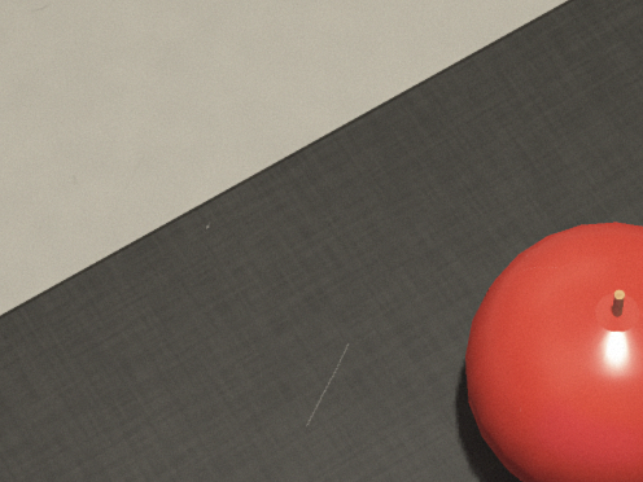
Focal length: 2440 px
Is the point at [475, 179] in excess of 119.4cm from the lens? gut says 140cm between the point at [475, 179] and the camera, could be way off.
no
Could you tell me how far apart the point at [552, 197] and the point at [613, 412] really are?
10.8cm
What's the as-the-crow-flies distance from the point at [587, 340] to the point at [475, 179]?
10.6cm
